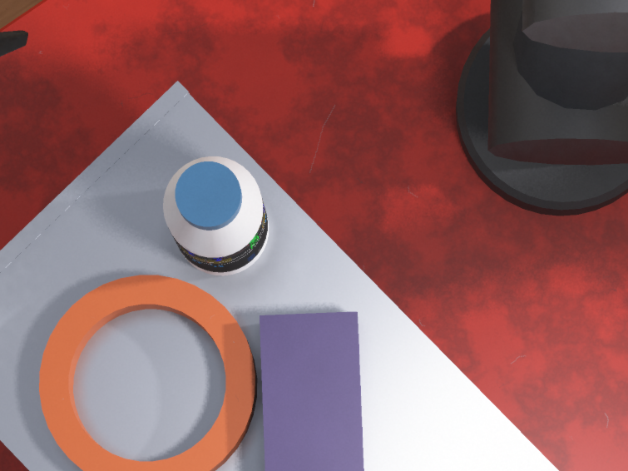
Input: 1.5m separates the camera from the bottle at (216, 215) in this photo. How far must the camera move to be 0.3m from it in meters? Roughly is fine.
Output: 1.2m
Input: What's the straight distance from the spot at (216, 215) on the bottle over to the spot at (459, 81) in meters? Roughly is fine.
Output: roughly 0.5m
